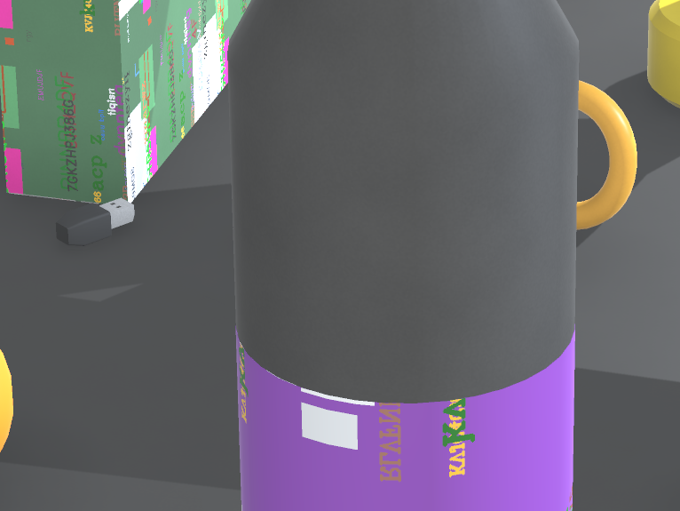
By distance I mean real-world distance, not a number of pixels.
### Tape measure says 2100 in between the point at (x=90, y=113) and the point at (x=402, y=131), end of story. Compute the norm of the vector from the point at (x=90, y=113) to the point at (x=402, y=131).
2100 in can't be right. It looks like about 19.3 in.

